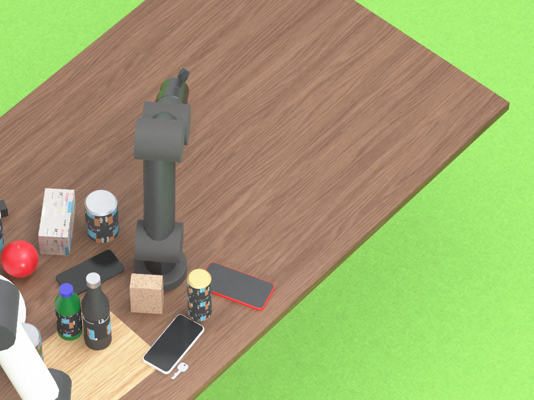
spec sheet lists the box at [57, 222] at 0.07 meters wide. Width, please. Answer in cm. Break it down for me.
True span = 7.0 cm, as given
Answer: 7.0 cm
